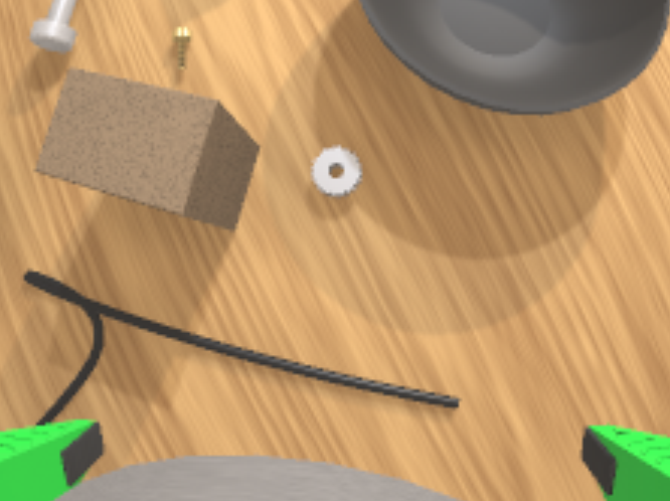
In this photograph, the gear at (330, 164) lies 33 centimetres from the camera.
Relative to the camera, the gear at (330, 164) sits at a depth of 33 centimetres.
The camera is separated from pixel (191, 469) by 5 centimetres.
